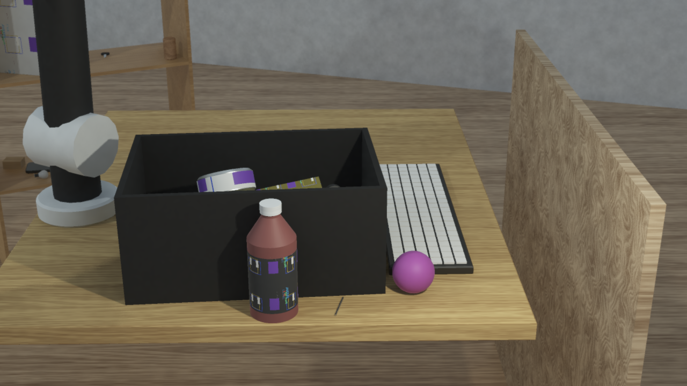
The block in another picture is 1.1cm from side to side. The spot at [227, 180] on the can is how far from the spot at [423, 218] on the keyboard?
38cm
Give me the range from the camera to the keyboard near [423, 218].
161cm
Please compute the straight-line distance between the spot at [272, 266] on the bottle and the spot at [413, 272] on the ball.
21cm
